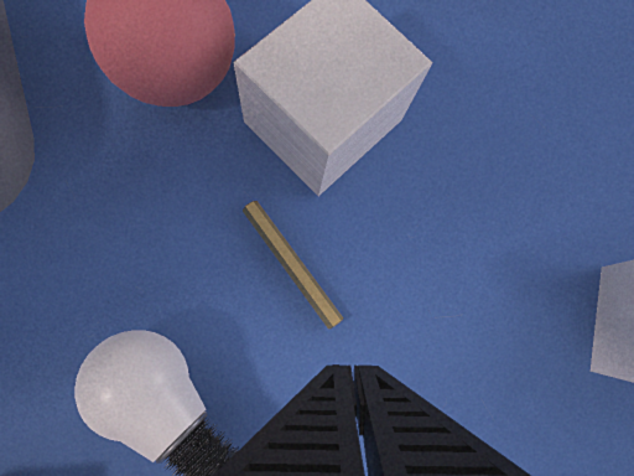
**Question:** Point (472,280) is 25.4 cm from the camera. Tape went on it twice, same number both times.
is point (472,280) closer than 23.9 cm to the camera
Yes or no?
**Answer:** no

